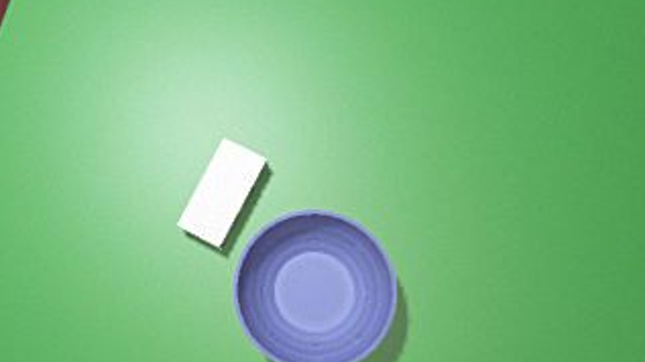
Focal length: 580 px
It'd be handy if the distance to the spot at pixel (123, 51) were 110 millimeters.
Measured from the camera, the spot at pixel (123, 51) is 465 millimeters away.
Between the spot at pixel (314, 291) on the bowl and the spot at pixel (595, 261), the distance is 192 millimeters.
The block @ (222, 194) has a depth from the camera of 420 millimeters.
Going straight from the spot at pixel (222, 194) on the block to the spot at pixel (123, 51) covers 156 millimeters.
